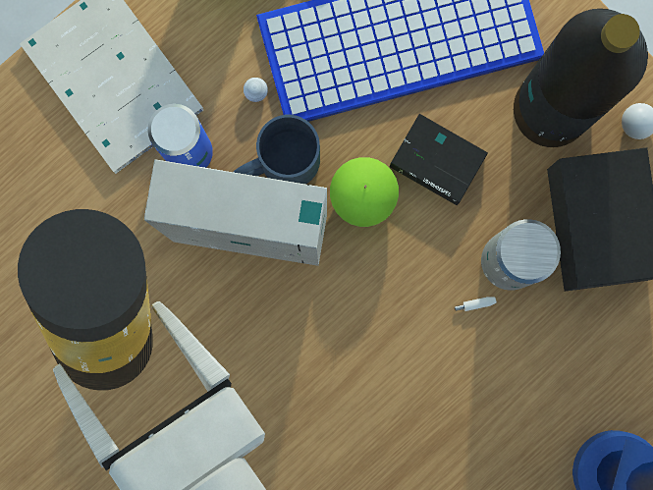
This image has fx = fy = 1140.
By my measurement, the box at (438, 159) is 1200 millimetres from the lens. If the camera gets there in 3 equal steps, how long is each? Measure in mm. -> That comes to 400 millimetres.
